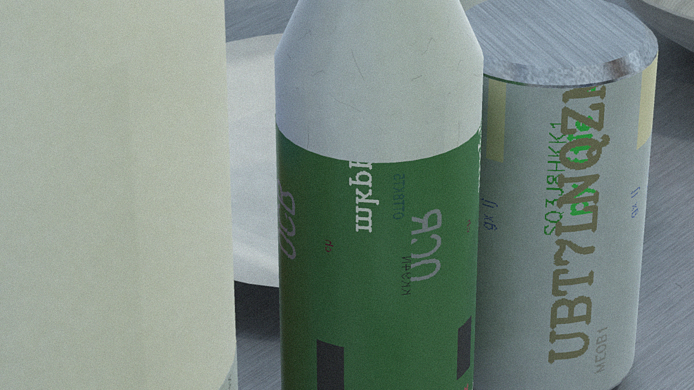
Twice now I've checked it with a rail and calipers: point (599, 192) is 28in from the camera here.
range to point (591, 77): 27in.
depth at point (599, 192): 28in.
